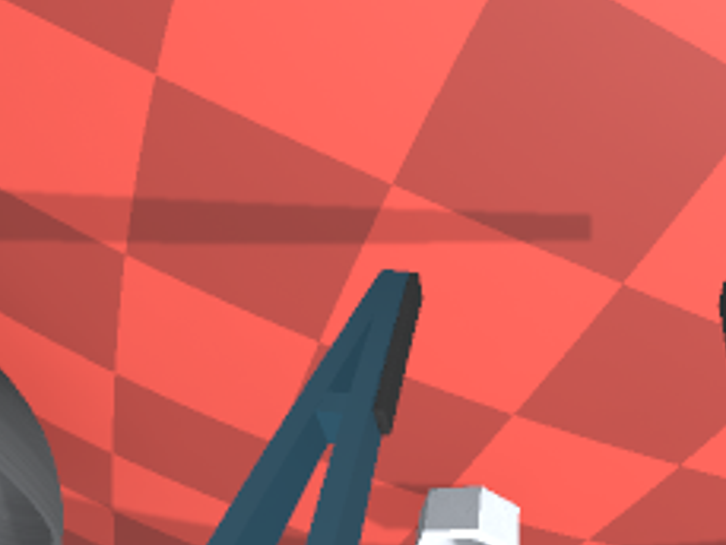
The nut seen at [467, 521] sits 17.9 centimeters from the camera.
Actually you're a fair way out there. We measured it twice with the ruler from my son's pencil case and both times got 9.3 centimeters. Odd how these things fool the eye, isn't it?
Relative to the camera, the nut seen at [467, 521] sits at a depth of 9.3 centimeters.
